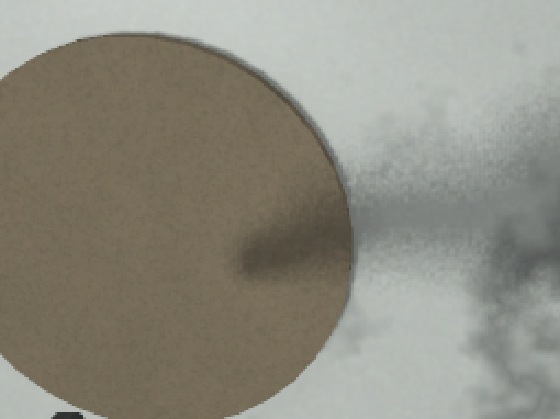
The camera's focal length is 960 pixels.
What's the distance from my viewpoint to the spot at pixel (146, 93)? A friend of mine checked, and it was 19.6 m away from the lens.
19.6 m can't be right. It looks like about 19.6 centimeters.

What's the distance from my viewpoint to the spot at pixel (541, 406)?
That's 21 centimeters.

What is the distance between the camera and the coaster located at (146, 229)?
Around 20.5 centimeters.

